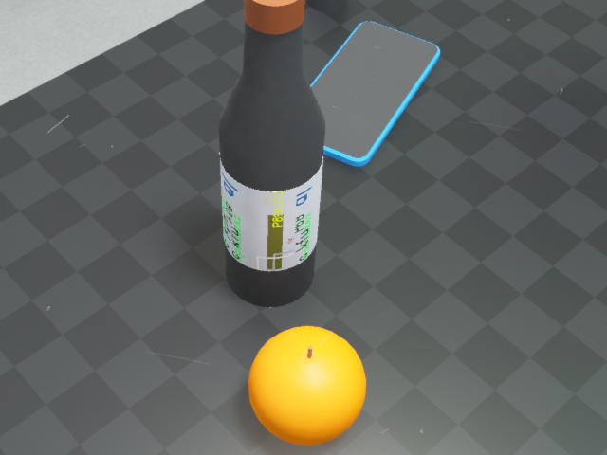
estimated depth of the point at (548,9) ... 81.7 cm.
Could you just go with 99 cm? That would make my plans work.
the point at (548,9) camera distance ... 81.7 cm.
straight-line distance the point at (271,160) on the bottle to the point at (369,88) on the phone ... 25.3 cm.
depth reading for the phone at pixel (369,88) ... 73.2 cm.
